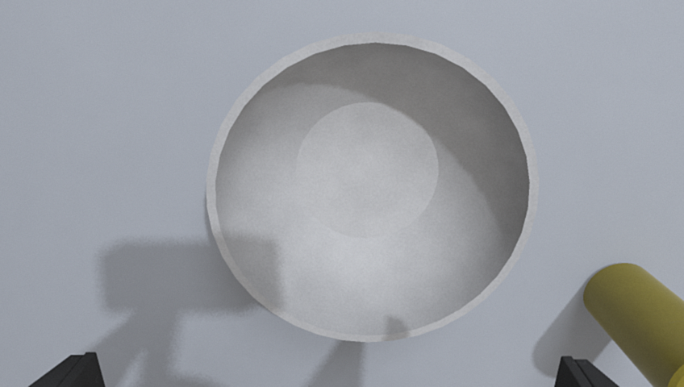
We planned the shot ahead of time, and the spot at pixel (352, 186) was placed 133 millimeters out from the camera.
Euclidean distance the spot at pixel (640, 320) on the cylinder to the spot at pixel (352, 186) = 90 millimeters
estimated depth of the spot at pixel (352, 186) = 133 millimeters
